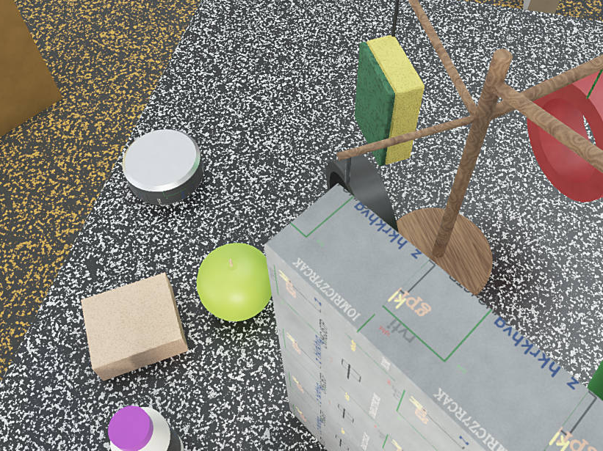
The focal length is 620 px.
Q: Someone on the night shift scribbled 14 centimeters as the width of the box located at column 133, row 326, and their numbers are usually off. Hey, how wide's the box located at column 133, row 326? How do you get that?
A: Depth ≈ 56.7 cm
Endpoints: (88, 341), (177, 312)
Span in the image = √((177 − 88)² + (341 − 312)²) = 94 px
Actual span = depth × span in the image ÷ focal length = 56.7 × 94 ÷ 620 = 8.6 cm
